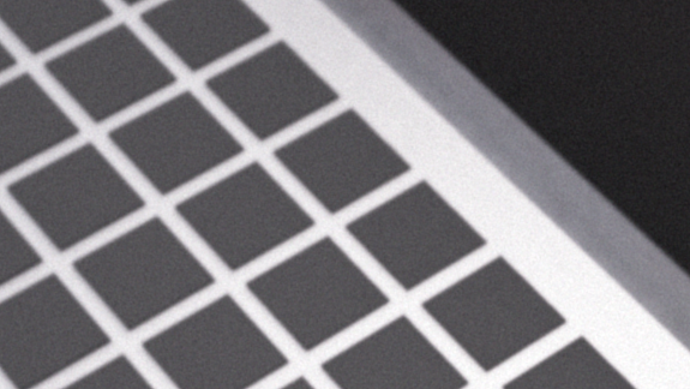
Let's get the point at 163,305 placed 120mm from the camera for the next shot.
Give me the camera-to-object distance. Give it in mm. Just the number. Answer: 355
